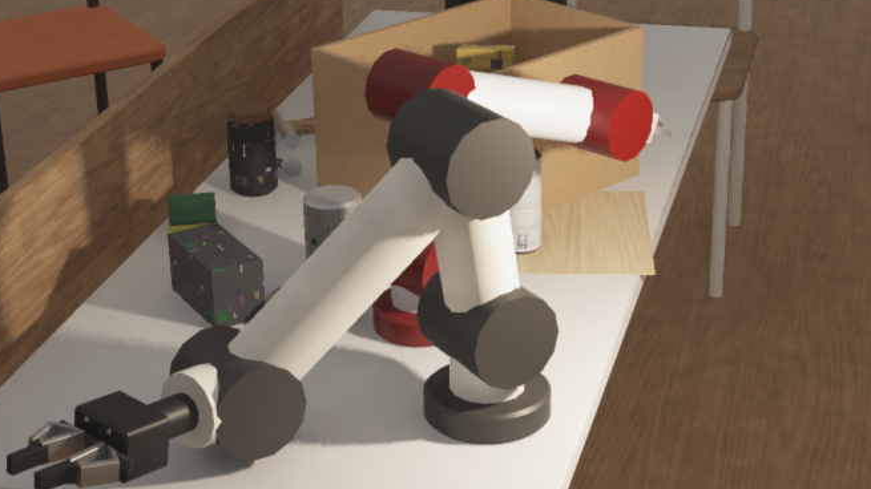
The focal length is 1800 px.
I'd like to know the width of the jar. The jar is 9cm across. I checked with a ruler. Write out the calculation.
Actual size ≈ 9.0 cm (as stated)
Answer: 9.0 cm
